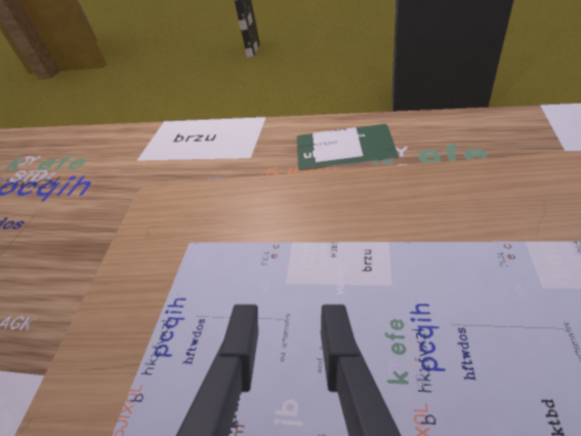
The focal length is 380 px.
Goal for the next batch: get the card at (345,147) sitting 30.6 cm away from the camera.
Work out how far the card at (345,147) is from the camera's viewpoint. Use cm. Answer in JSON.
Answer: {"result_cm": 34.4}
